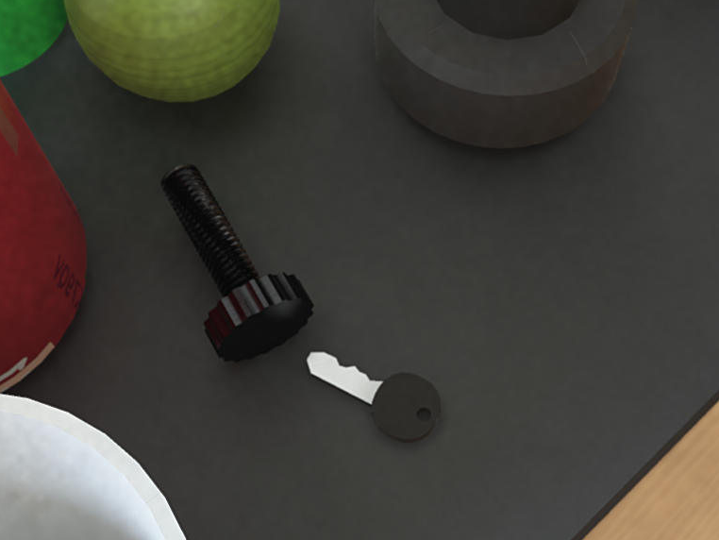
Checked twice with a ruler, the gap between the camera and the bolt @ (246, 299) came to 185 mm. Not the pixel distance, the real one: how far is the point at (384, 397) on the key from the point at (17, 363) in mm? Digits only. 70
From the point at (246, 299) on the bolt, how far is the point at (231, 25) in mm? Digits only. 56
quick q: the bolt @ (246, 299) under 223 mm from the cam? Yes.
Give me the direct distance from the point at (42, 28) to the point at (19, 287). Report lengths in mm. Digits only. 79
